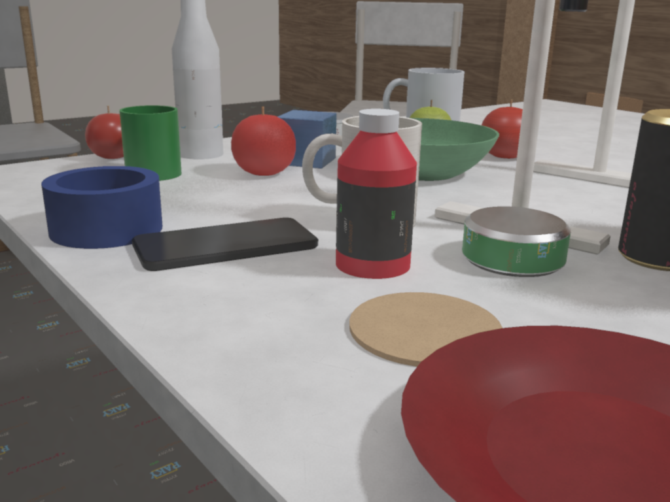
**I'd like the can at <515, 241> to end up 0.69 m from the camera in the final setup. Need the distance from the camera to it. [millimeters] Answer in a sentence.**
The camera sees the can at <515, 241> at a depth of 514mm.

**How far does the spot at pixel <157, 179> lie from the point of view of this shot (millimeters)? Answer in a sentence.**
The spot at pixel <157, 179> sits 600mm from the camera.

